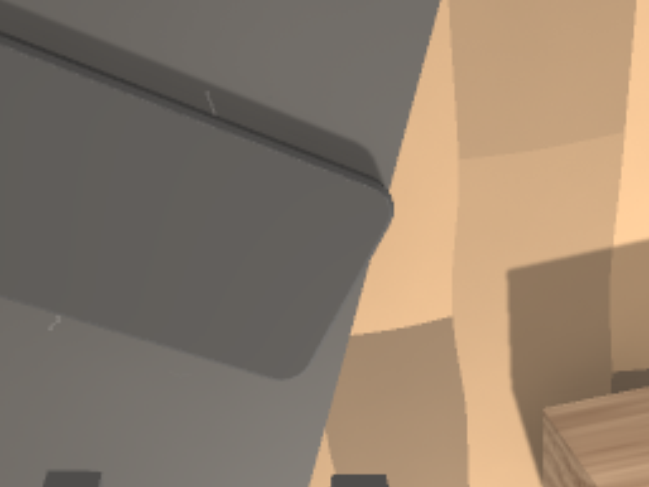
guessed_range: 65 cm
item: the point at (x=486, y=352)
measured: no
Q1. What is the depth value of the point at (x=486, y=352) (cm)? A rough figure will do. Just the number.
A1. 25

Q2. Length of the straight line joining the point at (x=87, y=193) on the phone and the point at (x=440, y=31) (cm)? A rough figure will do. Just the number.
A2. 11

